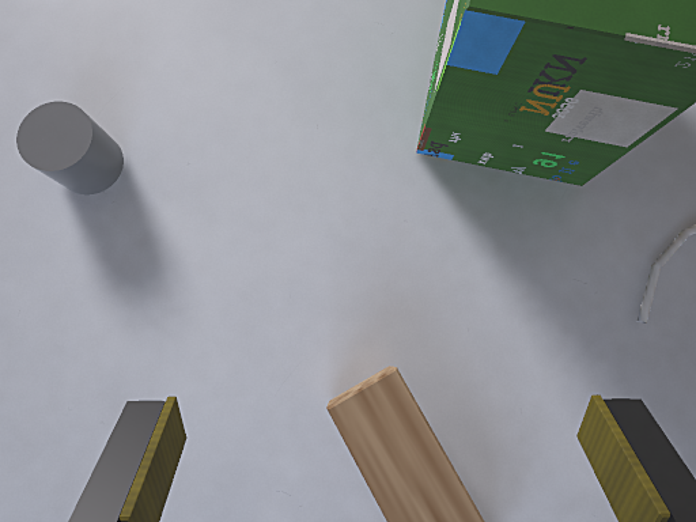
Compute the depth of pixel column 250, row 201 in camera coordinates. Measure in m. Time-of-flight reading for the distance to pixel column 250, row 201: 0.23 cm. It looks closer to 0.232 meters, so I'd double-check that 0.23 cm.
